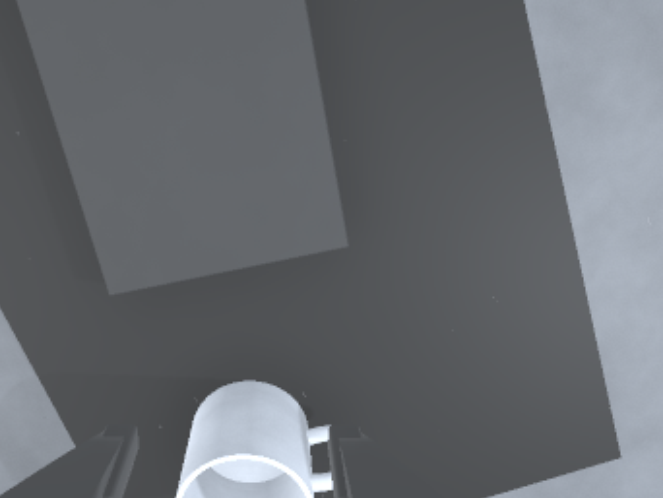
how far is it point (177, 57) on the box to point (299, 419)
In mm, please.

224

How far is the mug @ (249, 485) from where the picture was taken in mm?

474

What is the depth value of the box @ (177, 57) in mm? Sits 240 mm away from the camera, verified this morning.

240

